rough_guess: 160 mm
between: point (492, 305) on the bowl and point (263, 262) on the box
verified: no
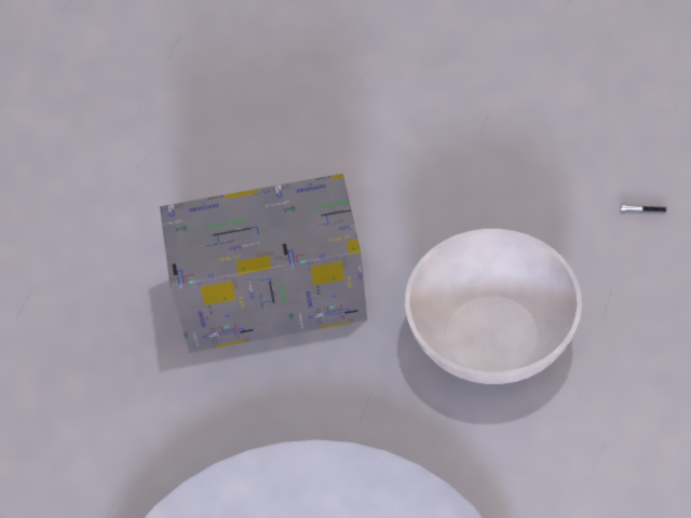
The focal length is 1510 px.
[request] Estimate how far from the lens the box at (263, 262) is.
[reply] About 929 mm
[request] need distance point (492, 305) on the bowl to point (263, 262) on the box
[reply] About 161 mm
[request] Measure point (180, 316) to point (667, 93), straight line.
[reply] About 395 mm
